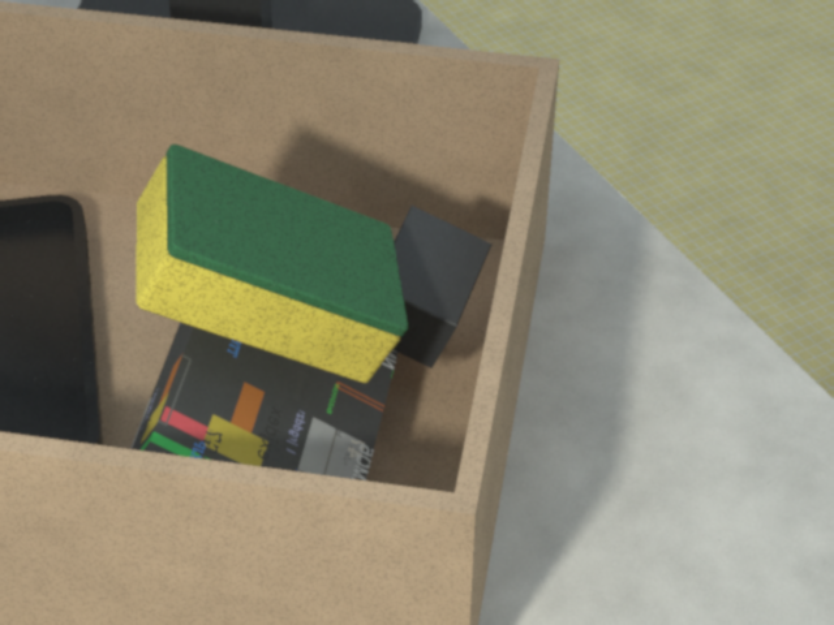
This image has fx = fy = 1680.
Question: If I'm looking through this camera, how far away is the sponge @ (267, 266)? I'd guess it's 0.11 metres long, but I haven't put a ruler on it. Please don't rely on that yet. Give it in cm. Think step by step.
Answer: Real span ~ 12.1 cm
Opposite edges: (137, 219), (404, 308)
Span in the image = sqrt((404 - 137)**2 + (308 - 219)**2) = 281 px
Distance = focal length * real span / span in the image = 1680 * 12.1 / 281 = 72.3 cm
